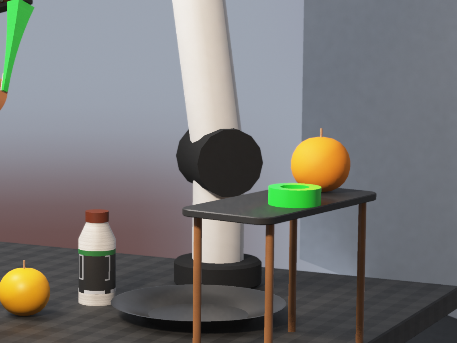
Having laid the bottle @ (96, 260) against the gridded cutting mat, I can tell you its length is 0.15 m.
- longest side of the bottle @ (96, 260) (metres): 0.15
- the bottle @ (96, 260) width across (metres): 0.06
